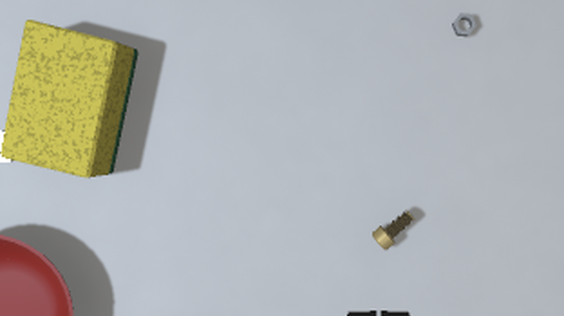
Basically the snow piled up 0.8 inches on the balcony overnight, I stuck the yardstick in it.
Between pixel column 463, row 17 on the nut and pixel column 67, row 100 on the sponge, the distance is 12 inches.
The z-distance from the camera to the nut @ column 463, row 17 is 15.1 inches.
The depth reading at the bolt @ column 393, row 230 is 15.5 inches.
